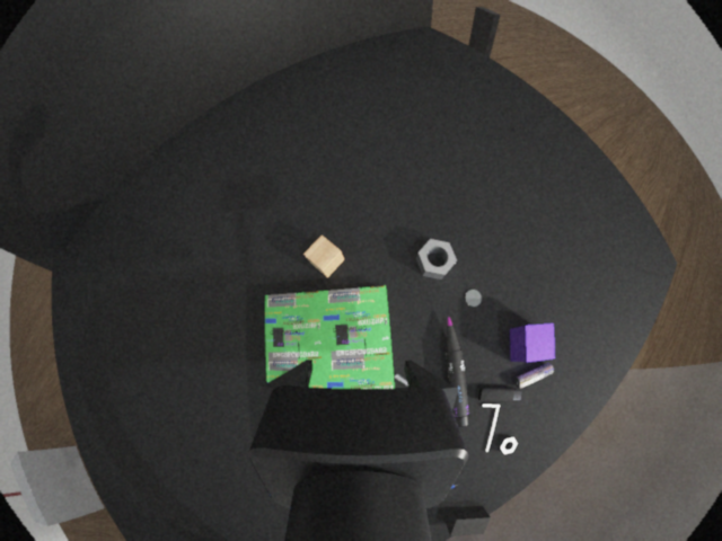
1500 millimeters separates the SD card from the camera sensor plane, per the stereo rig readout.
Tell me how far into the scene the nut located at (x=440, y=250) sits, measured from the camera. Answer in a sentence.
I'd say 295 millimeters.
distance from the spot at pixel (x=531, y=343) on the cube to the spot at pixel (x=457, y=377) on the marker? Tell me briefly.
Looks like 88 millimeters.
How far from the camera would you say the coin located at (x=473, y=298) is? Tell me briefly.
Close to 284 millimeters.
